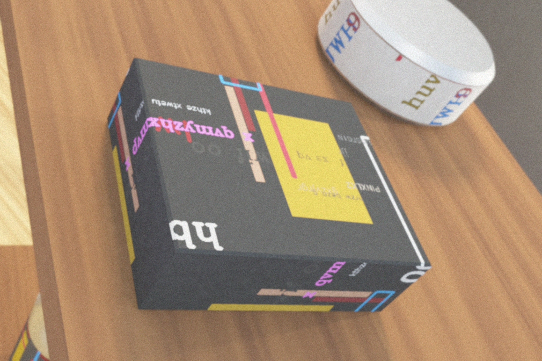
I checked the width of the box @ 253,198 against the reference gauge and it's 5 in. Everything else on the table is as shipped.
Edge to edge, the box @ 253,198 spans 5 in.
